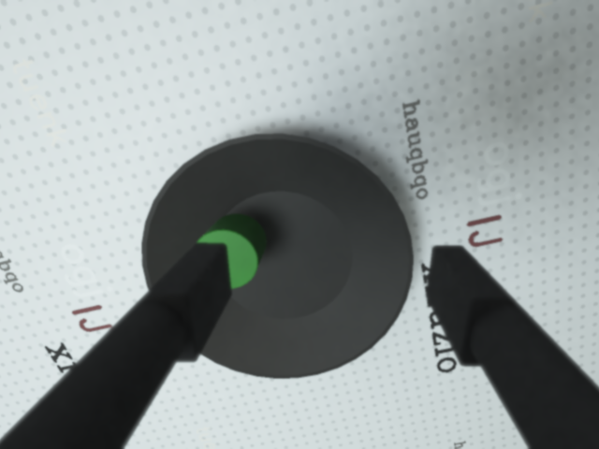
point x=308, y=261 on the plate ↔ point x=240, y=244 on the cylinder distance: 2.2 in
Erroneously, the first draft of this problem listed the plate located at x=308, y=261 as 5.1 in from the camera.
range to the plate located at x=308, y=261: 8.9 in
